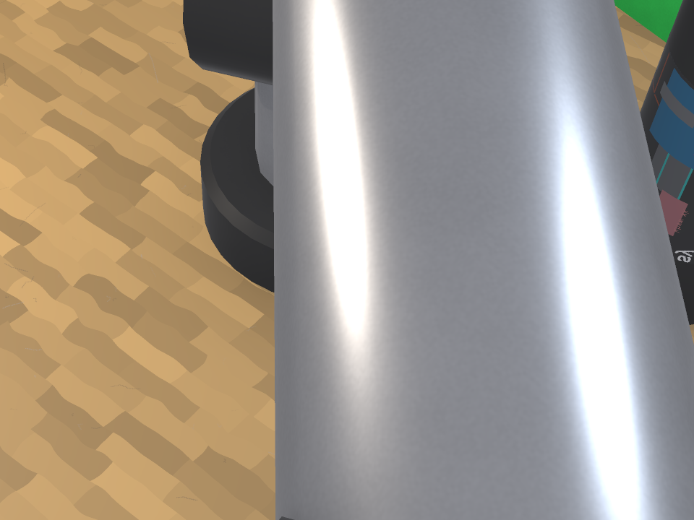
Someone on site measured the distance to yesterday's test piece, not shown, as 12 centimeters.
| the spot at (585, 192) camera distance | 14.5 centimeters. |
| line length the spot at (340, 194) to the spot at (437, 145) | 1.6 centimeters. |
